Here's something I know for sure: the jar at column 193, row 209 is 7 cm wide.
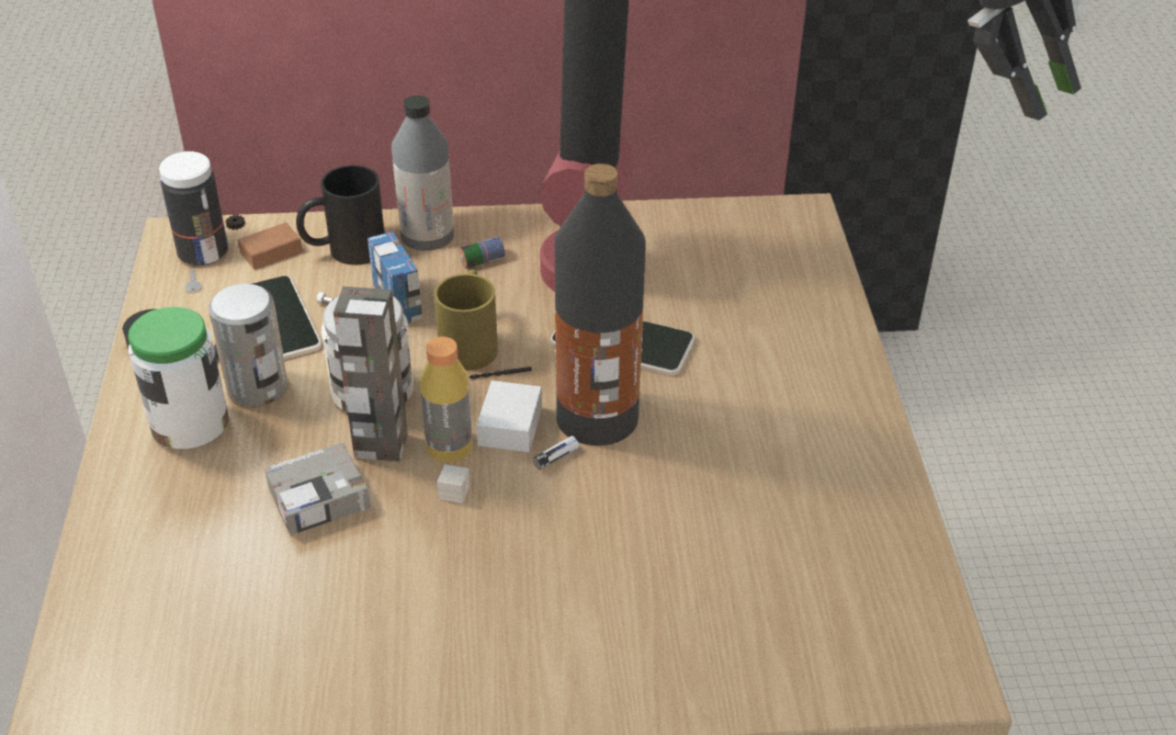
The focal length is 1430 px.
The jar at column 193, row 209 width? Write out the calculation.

Physical span ≈ 7.0 cm (from the question)
There's nothing to calculate: the width is 7.0 cm.
